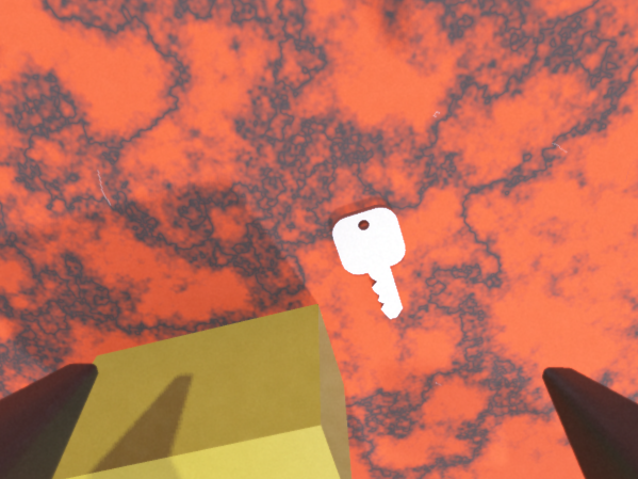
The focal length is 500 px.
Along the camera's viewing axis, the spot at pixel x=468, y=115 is 15.3 cm out.
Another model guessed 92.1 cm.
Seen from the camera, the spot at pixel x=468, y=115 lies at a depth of 15.3 cm.
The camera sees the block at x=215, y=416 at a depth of 14.3 cm.
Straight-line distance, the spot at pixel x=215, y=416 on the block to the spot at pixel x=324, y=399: 3.2 cm.
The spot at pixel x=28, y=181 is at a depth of 16 cm.
